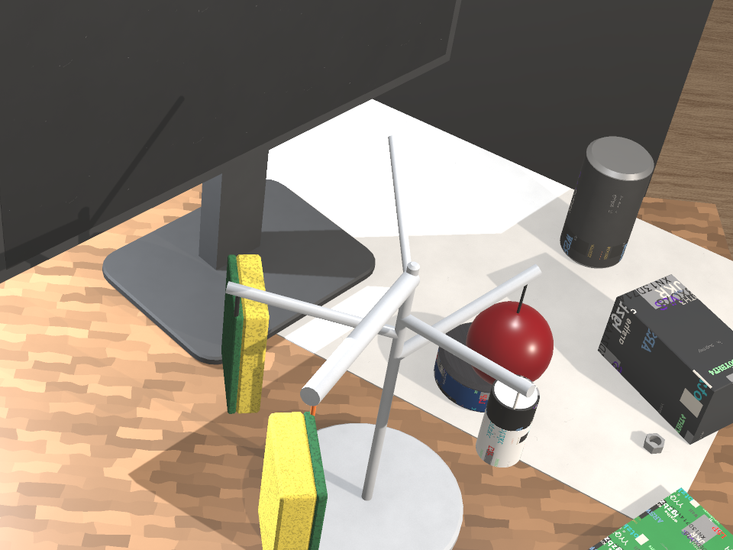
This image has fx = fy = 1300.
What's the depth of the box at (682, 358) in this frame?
Estimated at 112 centimetres.
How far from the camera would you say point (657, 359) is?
Somewhere near 114.6 centimetres.
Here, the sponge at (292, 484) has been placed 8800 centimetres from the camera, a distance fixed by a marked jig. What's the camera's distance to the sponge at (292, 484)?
8800 centimetres can't be right. It looks like about 74.4 centimetres.
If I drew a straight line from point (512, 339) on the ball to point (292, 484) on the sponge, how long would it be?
It comes to 27.2 centimetres.
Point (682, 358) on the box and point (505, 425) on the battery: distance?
Just about 30.7 centimetres.
